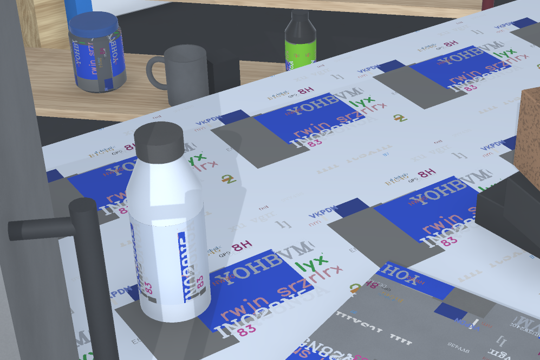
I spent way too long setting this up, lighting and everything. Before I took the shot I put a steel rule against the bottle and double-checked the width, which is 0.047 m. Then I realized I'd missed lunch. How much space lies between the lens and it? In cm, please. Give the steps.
Physical size = 4.7 cm (given)
Edge pixels: (130, 225), (204, 218)
Size in the image = √((204 − 130)² + (225 − 218)²) = 74 px
Focal length ≈ 1080 px
Depth = focal length × physical size / size in the image = 1080 × 4.7 / 74 = 68.6 cm
